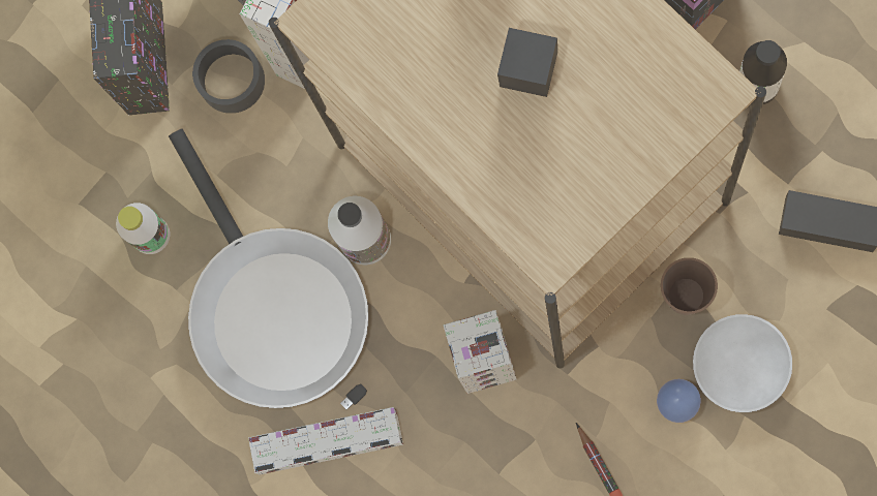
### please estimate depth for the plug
It's roughly 2.68 m from the lens.

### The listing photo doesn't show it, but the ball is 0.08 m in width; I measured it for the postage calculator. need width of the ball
Using the given value, 0.08 m.

